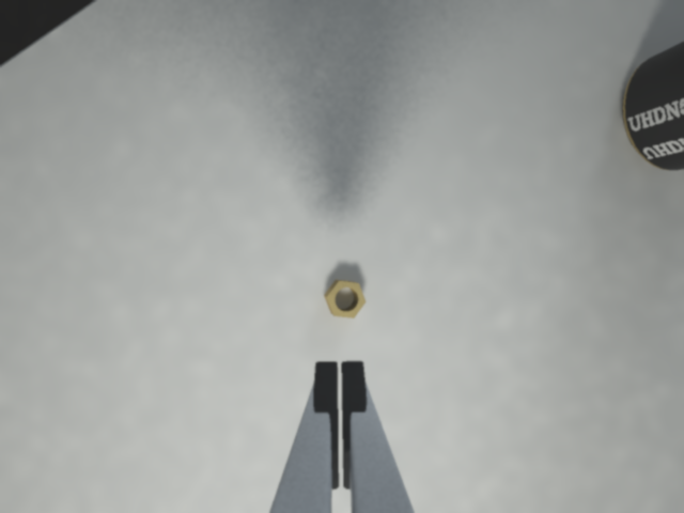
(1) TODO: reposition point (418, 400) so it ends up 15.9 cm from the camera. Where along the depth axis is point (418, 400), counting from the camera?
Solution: 18.7 cm
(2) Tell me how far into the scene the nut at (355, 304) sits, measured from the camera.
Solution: 17.3 cm
